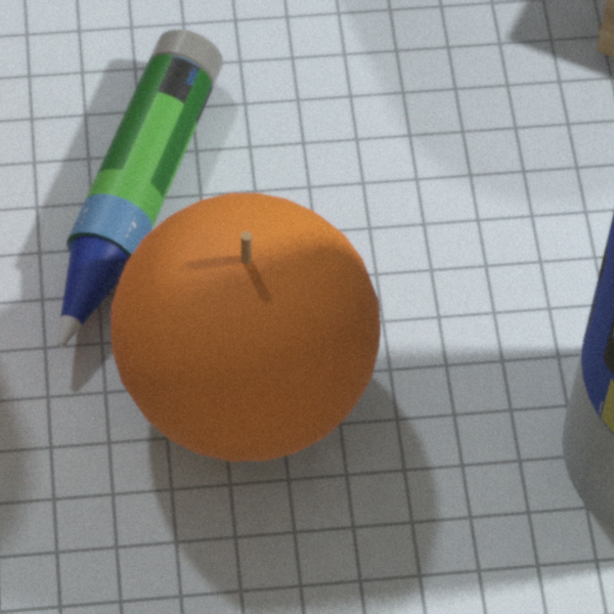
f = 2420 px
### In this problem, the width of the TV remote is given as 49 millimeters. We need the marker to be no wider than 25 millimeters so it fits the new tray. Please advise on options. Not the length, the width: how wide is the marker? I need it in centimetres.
About 1.9 centimetres

